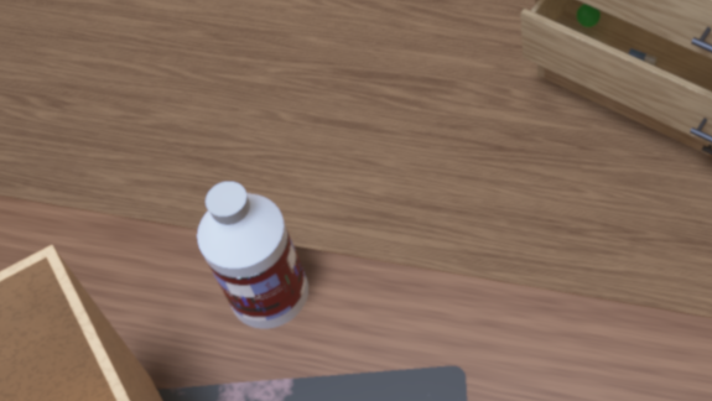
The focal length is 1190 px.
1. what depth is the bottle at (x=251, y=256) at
The bottle at (x=251, y=256) sits about 919 millimetres away.
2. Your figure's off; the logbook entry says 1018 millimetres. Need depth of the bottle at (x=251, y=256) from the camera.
That's 1018 millimetres.
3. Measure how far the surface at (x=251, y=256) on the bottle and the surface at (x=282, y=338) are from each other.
It comes to 125 millimetres.
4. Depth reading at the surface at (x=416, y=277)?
The camera is 1123 millimetres from the surface at (x=416, y=277).
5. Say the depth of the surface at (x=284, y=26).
The depth is 2625 millimetres.
